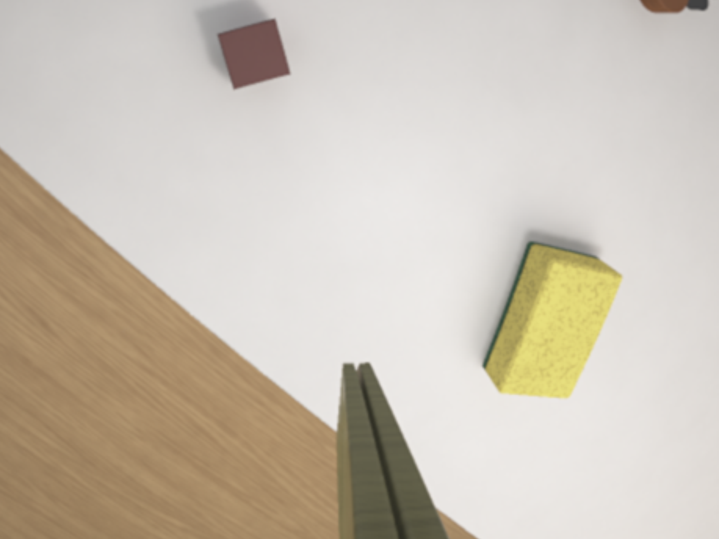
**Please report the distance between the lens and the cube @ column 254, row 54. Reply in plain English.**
Roughly 0.27 m.

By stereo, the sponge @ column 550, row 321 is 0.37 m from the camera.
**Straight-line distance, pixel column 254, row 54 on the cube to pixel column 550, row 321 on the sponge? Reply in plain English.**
I get 0.27 m.

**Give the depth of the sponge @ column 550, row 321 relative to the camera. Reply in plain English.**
0.37 m.

